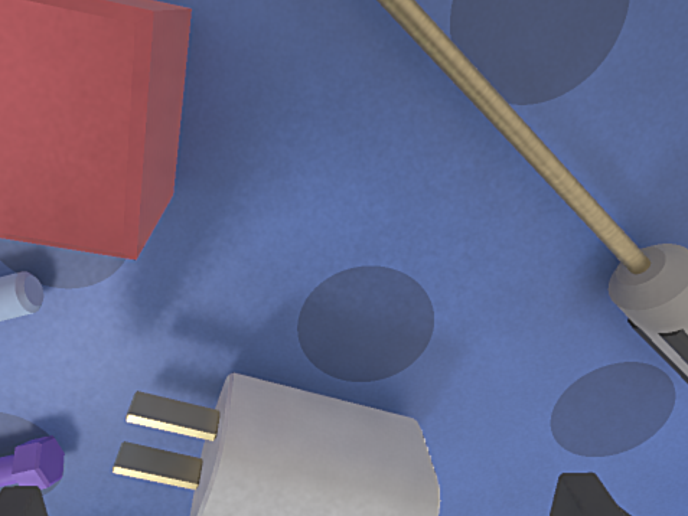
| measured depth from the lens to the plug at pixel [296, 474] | 86 millimeters |
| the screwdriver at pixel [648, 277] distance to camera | 92 millimeters |
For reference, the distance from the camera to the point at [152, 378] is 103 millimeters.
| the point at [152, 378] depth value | 103 millimeters |
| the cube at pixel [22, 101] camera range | 53 millimeters |
